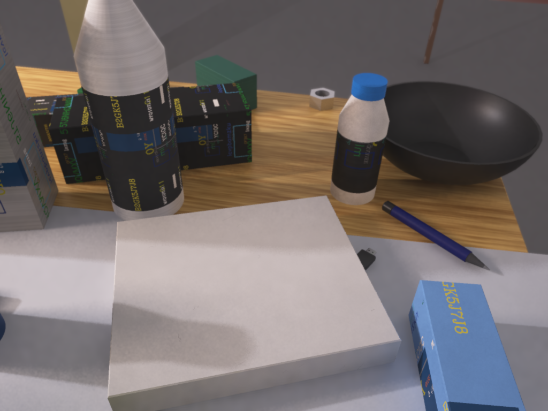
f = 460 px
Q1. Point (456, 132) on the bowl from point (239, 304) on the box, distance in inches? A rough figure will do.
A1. 15 in.

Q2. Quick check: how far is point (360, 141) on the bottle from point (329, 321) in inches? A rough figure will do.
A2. 7 in.

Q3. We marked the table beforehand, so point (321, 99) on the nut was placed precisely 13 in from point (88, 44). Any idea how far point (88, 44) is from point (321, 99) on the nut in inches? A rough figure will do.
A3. 13 in.

